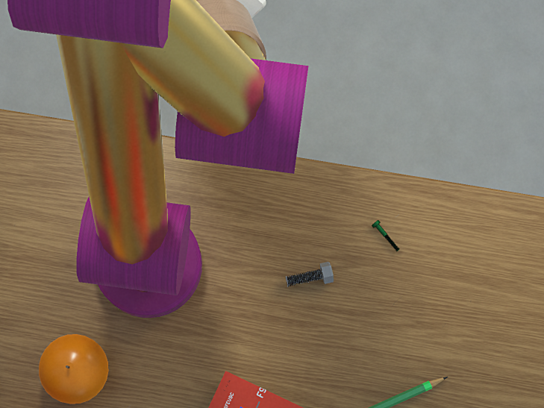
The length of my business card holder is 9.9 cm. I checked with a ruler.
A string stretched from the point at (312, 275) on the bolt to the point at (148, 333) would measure 17.7 cm.
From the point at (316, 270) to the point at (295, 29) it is 86.5 cm.
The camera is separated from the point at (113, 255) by 104.1 cm.
